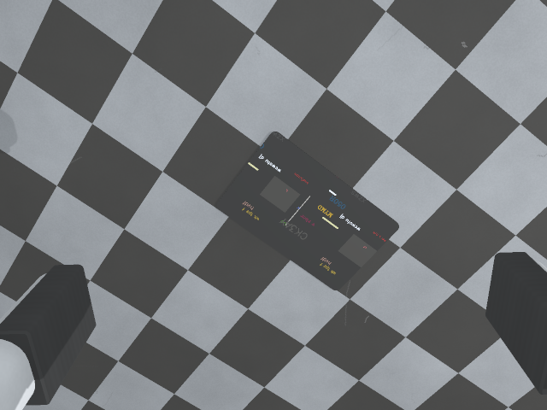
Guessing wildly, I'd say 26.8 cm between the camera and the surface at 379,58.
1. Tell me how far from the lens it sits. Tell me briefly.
Looks like 21.4 cm.
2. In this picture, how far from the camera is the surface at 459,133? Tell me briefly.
Roughly 22.5 cm.
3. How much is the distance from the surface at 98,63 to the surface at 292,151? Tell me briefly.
That's roughly 10.5 cm.
